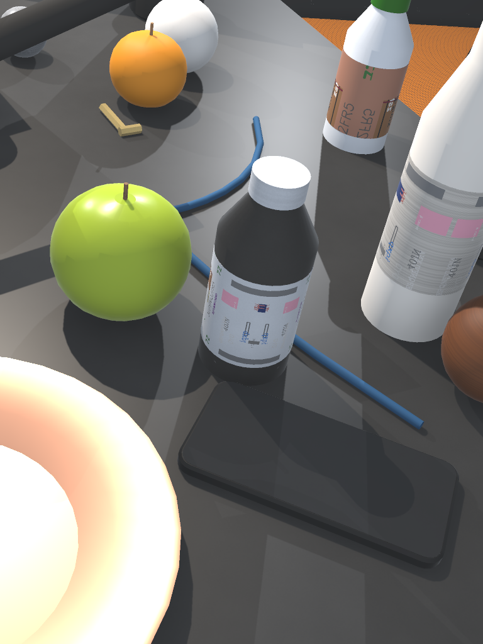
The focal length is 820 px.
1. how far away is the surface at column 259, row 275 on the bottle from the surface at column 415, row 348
0.149 m.
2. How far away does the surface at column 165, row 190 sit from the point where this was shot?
0.613 m.
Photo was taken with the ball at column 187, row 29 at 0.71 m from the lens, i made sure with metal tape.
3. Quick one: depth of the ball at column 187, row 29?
0.71 m.
